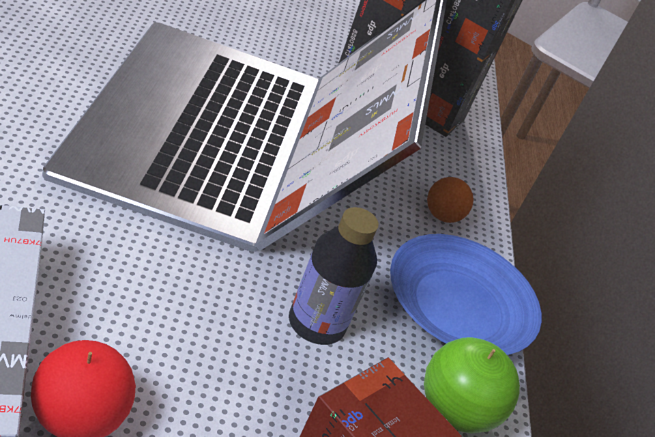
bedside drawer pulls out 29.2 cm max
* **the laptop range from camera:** 93 cm
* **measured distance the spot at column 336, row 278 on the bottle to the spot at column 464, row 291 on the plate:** 20.1 cm
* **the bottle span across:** 5.2 cm
